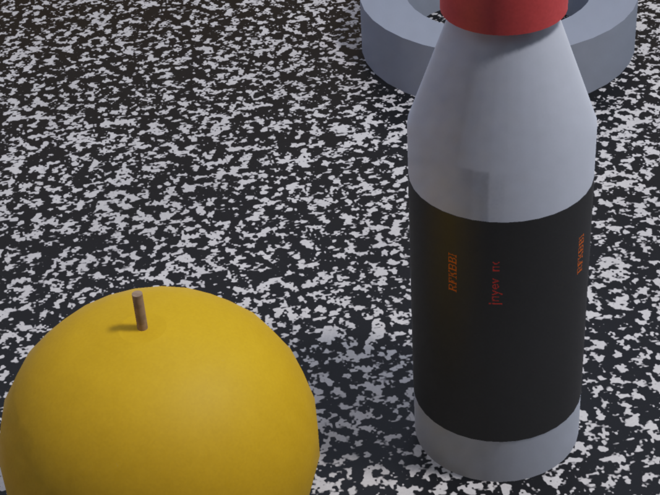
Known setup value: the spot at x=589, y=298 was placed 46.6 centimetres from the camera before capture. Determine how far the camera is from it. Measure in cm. 46.6 centimetres
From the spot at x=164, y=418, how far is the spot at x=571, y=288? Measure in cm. 11.1 centimetres
